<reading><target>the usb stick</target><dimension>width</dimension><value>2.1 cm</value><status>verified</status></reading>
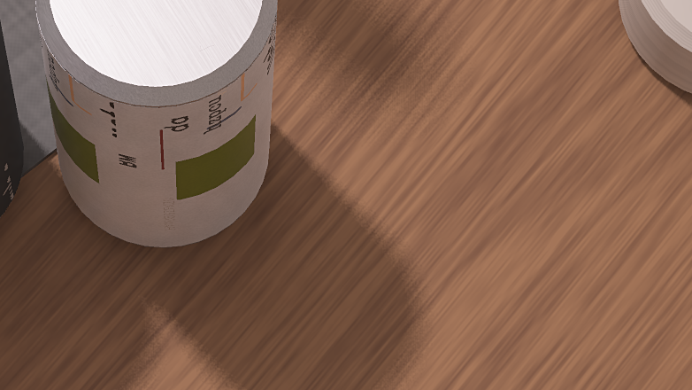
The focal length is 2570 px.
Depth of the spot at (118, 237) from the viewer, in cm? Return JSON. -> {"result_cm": 79.2}
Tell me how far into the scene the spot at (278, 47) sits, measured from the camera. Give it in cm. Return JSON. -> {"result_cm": 82.6}
